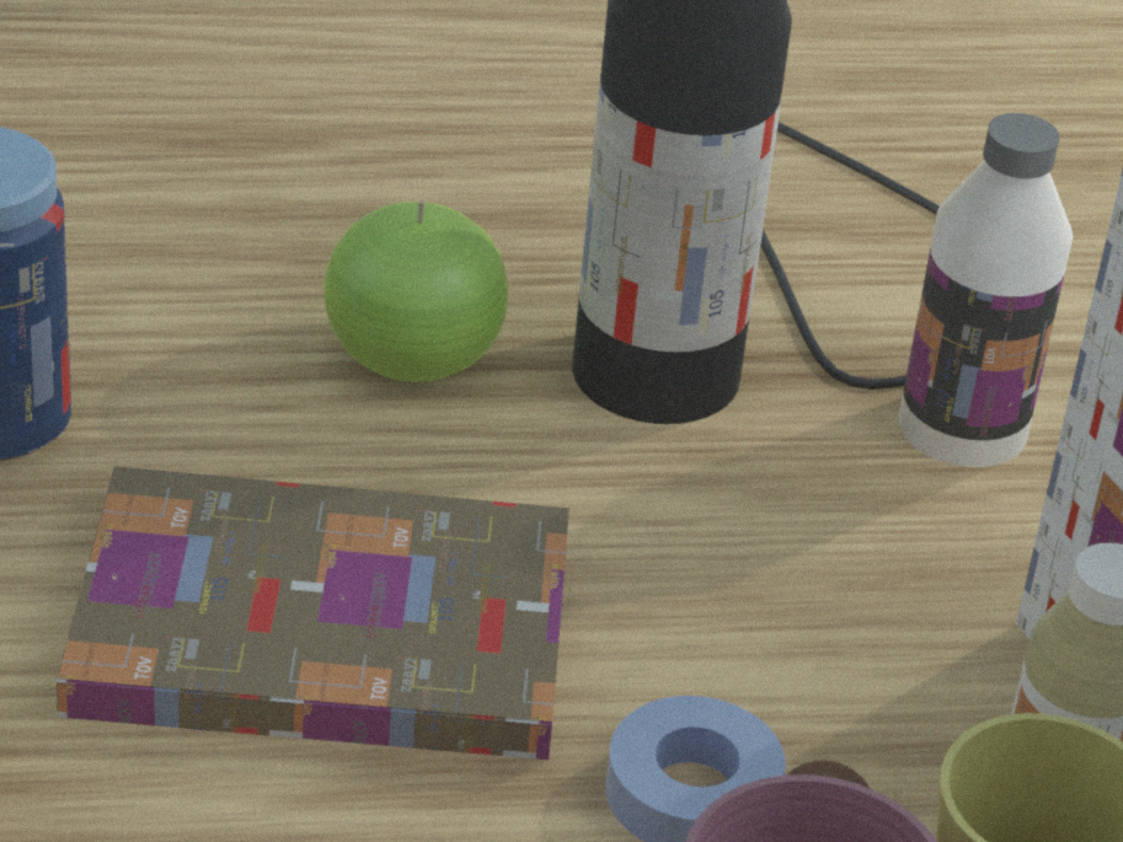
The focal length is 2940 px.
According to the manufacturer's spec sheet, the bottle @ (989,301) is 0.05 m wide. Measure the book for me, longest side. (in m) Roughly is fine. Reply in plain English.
0.16 m end to end.
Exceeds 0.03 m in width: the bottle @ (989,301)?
yes
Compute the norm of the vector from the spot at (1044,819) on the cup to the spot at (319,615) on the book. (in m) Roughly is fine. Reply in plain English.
It comes to 0.26 m.
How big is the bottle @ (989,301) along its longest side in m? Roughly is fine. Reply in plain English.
0.14 m end to end.
